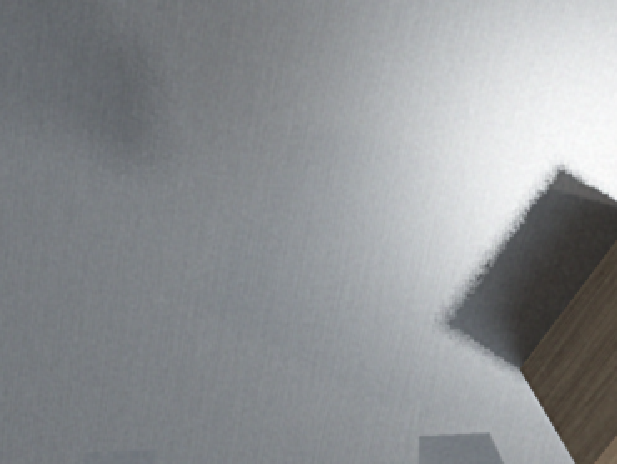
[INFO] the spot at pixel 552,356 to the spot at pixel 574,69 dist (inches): 2.7
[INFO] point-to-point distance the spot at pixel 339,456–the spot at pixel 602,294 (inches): 3.1
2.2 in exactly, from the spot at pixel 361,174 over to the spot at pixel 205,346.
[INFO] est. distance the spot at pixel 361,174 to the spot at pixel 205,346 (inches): 2.2
